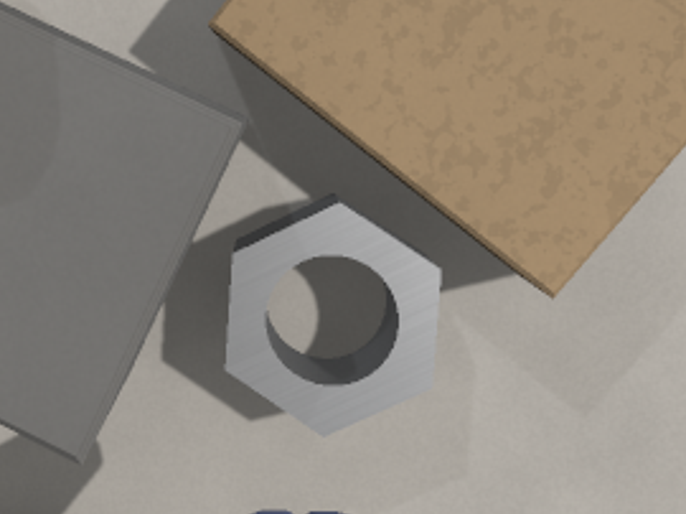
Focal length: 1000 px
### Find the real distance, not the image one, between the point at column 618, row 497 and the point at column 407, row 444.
3.6 cm

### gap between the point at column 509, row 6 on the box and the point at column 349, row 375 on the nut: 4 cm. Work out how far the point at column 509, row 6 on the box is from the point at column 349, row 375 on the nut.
4 cm

